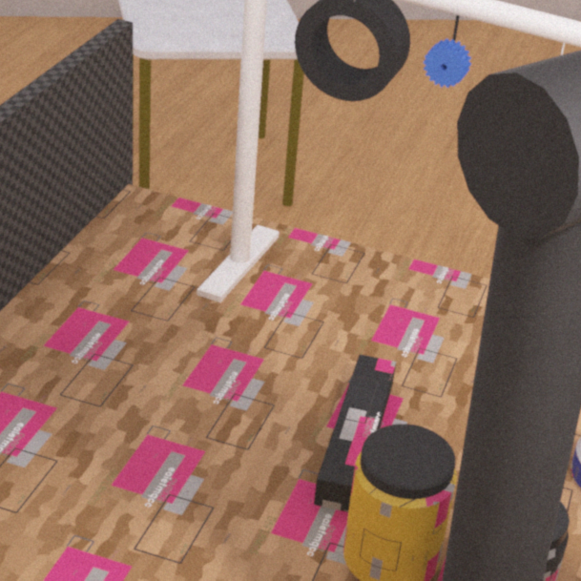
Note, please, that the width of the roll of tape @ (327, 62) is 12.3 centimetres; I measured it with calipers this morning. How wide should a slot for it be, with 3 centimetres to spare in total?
15.3 centimetres

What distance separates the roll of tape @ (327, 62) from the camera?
around 130.4 centimetres

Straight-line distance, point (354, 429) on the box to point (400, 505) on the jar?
around 19.3 centimetres

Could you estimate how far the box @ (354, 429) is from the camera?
around 119.2 centimetres

